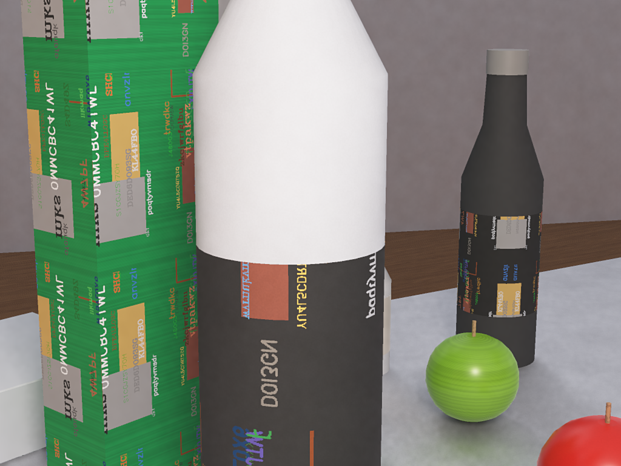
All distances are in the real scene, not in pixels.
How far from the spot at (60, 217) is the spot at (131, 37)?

0.099 metres

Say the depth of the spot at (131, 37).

0.511 metres

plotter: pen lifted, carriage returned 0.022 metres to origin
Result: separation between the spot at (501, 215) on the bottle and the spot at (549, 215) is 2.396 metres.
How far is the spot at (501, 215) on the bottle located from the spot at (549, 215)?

2.396 metres

